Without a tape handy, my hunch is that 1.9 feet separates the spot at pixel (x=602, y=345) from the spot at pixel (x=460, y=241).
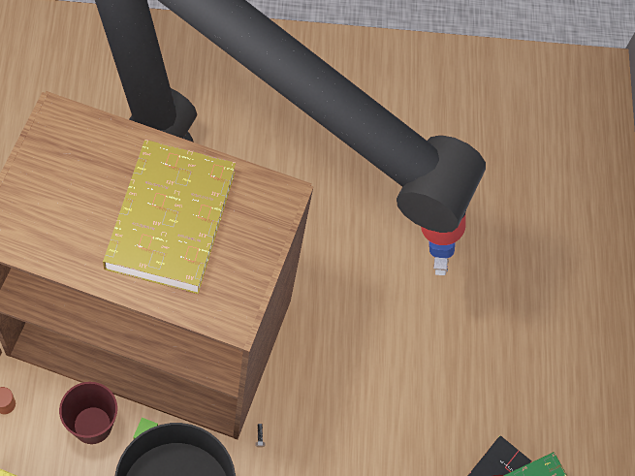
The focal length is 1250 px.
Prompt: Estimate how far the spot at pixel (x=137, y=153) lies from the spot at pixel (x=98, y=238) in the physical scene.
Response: 0.4 feet

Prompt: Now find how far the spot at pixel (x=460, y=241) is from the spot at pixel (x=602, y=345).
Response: 0.9 feet

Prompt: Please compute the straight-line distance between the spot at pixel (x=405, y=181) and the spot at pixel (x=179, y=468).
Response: 1.9 feet

